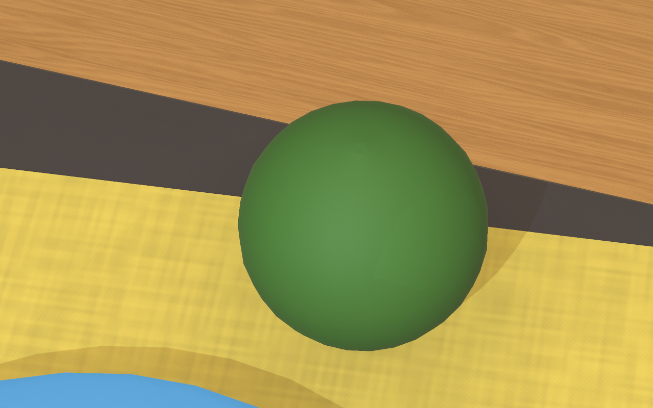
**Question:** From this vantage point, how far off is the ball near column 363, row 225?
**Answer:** Looks like 55 centimetres.

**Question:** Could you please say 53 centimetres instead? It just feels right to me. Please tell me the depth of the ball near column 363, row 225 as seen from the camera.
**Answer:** Close to 55 centimetres.

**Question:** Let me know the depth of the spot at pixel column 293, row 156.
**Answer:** 56 centimetres or so.

